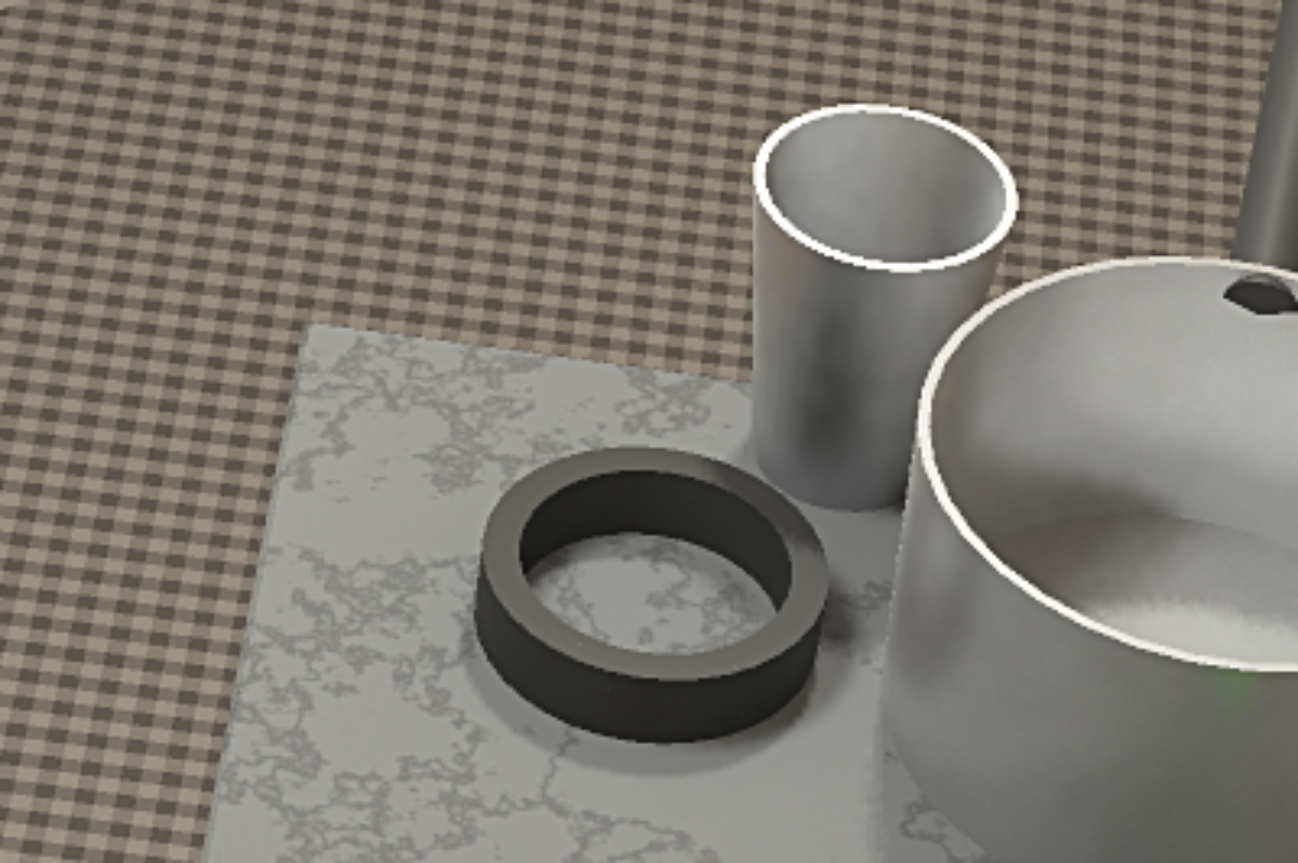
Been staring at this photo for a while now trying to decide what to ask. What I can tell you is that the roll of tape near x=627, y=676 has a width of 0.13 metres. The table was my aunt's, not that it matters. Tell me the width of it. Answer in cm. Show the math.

Real size ≈ 13.0 cm (from the question)
There's nothing to calculate: the width is 13.0 cm.
